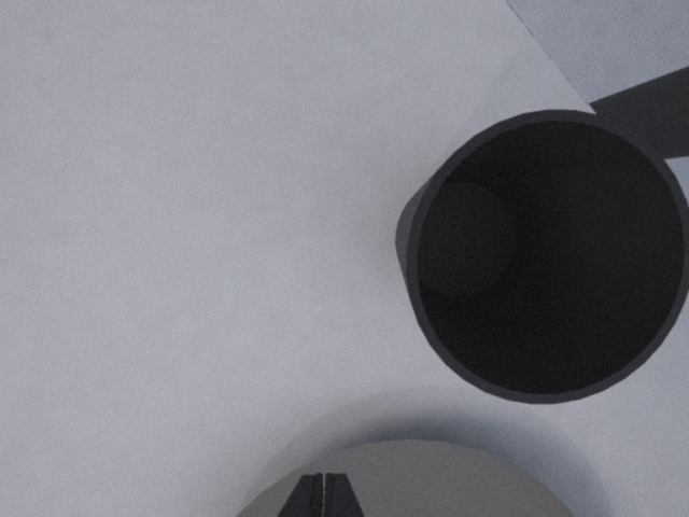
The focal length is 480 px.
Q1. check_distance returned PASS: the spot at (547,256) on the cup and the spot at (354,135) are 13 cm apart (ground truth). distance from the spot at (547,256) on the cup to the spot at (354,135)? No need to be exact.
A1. 13 cm

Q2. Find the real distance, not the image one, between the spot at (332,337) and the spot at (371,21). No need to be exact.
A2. About 19 cm

